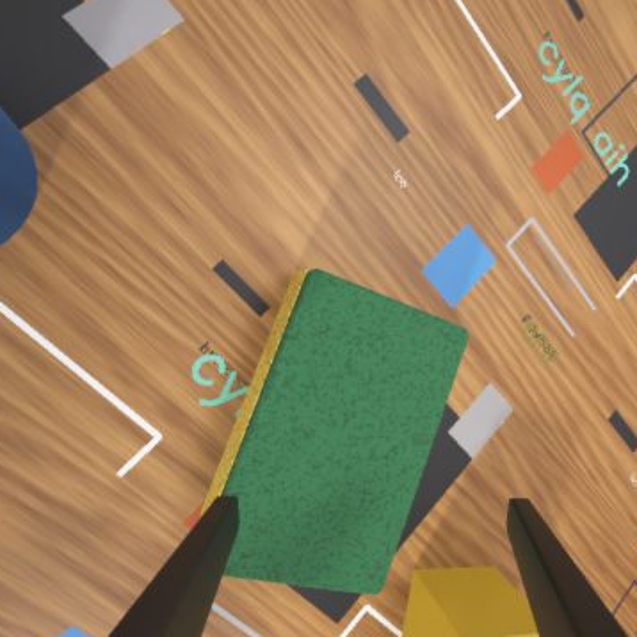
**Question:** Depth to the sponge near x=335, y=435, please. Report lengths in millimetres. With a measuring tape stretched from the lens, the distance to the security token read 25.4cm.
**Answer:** 149 mm

